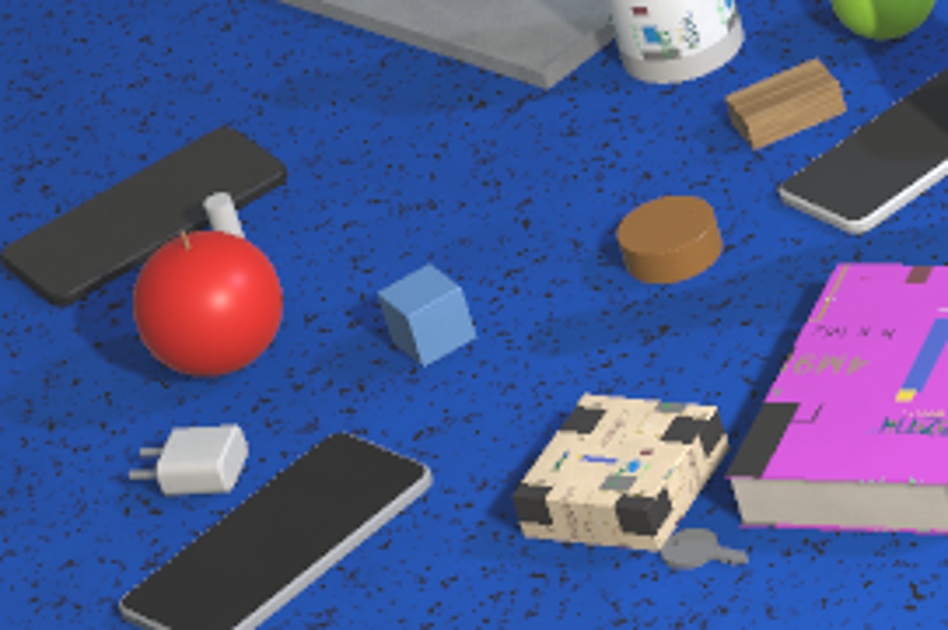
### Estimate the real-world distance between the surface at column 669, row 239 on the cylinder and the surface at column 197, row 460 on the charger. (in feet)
roughly 0.9 ft

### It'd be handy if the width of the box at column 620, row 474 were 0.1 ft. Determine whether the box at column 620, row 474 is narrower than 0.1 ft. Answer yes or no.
no

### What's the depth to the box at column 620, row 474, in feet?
roughly 8.9 ft

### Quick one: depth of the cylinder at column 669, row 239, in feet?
roughly 9.5 ft

